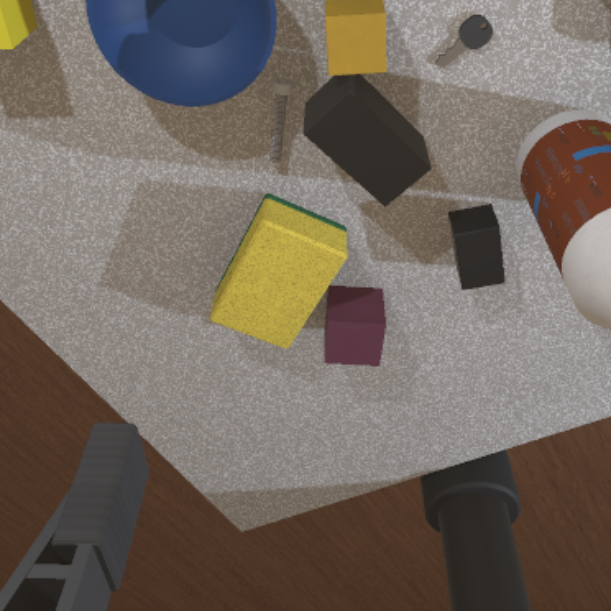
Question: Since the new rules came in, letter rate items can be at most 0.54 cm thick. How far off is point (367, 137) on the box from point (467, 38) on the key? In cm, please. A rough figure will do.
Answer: About 8 cm.

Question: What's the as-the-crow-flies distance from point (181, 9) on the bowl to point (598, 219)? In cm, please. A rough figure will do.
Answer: About 26 cm.

